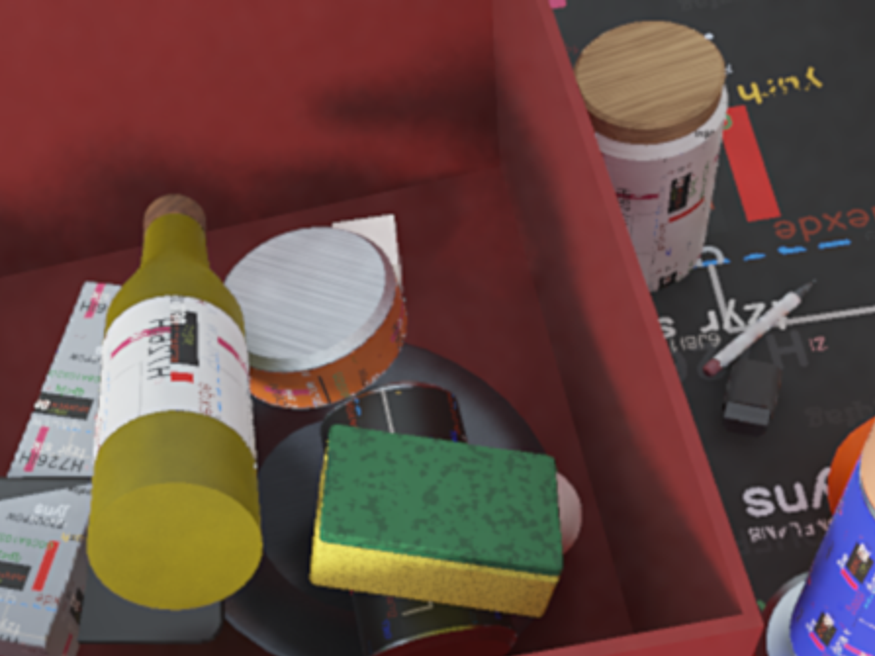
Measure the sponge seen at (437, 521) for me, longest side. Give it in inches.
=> About 3.5 inches.
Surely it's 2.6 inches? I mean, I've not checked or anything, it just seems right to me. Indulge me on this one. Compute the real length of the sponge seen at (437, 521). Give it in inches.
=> Roughly 3.5 inches.
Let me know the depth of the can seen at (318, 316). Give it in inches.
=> Somewhere near 21.4 inches.
